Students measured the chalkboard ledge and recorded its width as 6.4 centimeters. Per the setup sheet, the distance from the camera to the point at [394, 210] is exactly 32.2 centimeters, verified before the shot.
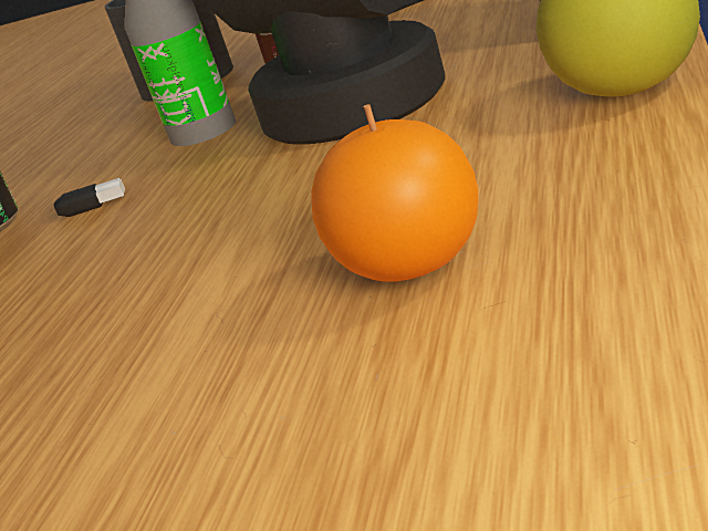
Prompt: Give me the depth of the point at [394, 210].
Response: 32.2 centimeters.

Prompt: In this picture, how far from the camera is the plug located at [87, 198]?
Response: ~52.3 centimeters.

